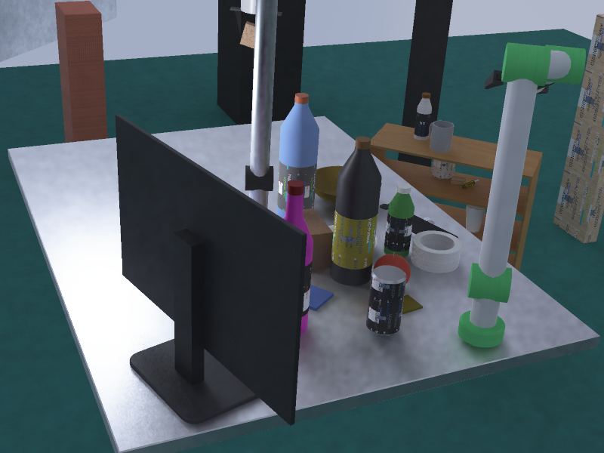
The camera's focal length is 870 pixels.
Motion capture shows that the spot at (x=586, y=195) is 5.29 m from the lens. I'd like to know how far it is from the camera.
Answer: 5.29 m
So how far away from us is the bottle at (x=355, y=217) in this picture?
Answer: Approximately 2.32 m
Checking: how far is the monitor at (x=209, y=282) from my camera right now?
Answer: Approximately 1.85 m
